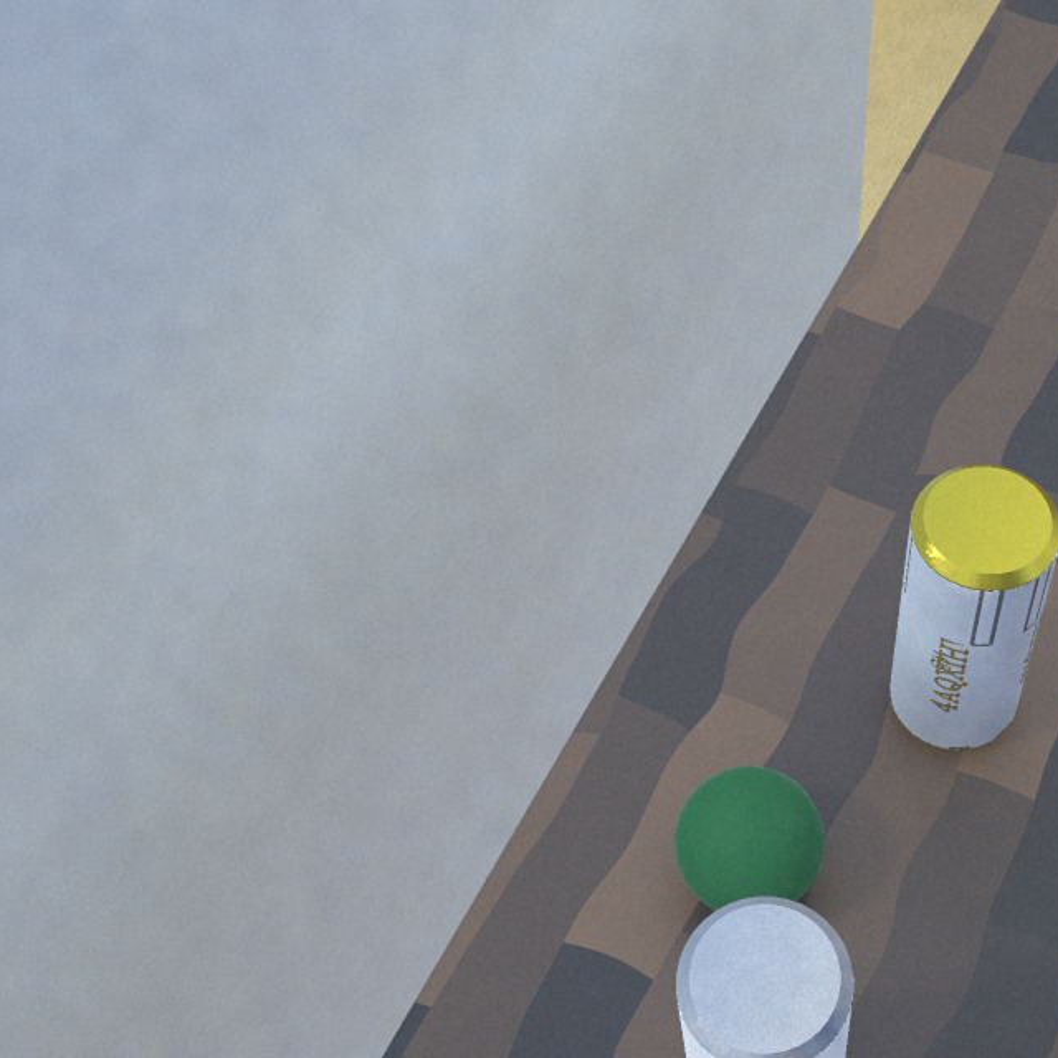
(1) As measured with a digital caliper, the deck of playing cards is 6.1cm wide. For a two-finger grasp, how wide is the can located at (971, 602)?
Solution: 5.1cm
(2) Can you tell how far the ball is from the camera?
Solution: 59.9cm
